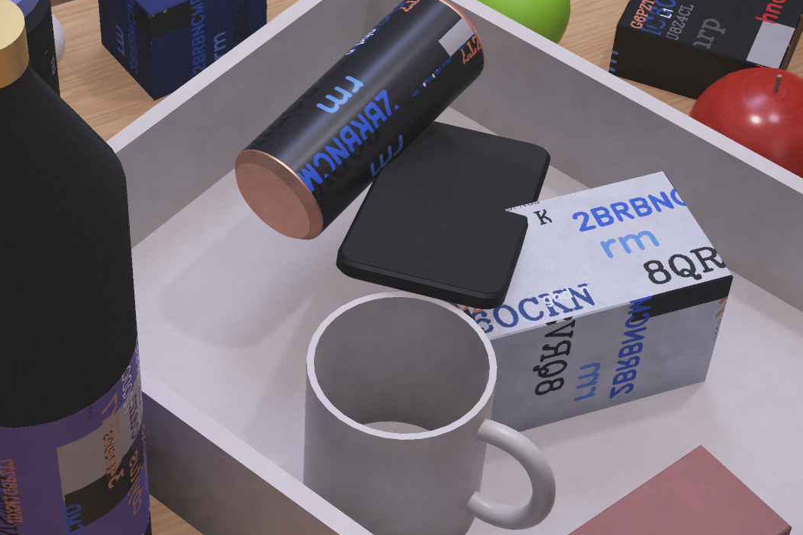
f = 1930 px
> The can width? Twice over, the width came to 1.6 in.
The answer is 1.6 in.
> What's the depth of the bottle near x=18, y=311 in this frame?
20.3 in from the camera.
